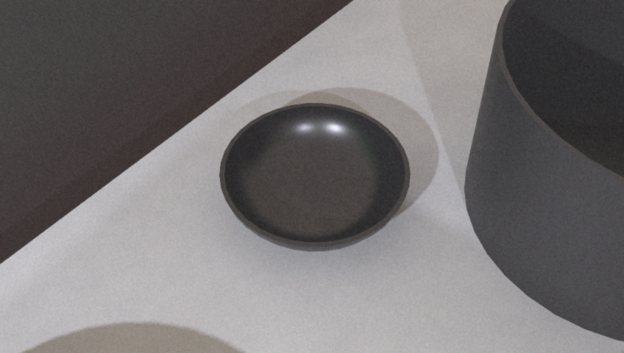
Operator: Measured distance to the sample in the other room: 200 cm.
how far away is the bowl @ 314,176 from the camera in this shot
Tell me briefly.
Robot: Close to 43.6 cm.
